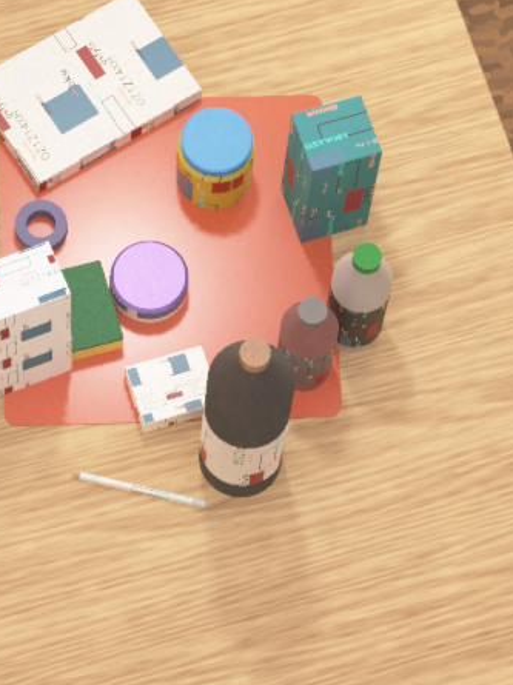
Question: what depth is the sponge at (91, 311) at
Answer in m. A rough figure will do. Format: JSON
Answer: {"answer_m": 3.3}

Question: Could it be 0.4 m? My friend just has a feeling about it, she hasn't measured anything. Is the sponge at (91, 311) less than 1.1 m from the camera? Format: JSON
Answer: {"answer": false}

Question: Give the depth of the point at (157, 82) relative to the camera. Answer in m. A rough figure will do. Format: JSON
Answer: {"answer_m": 3.4}

